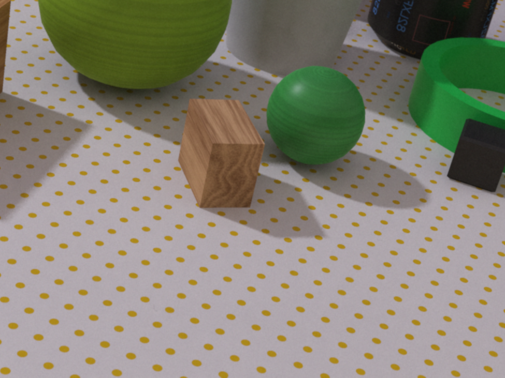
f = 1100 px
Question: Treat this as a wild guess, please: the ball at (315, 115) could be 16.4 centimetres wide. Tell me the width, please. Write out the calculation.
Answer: Distance from the camera: about 43.4 cm
Edges: (267, 115), (364, 115)
Span in pixels = 364 - 267 = 97 px
Physical span = distance from the camera * span in pixels / focal length = 43.4 * 97 / 1100 = 3.8 cm
